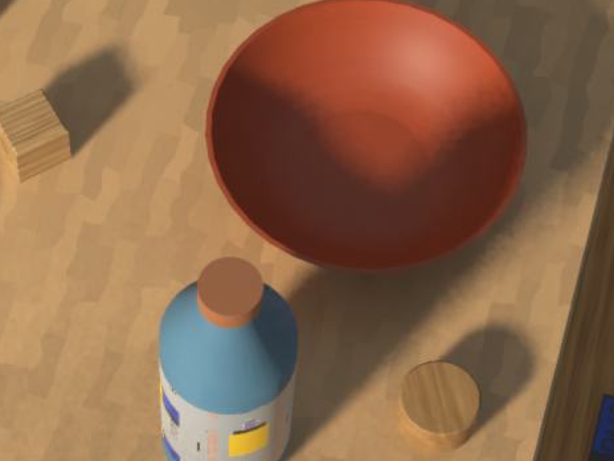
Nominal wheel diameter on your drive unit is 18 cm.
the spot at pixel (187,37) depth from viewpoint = 130.5 cm
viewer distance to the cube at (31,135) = 123.4 cm
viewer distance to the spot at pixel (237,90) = 125.2 cm
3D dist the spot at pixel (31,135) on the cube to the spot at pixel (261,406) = 23.6 cm
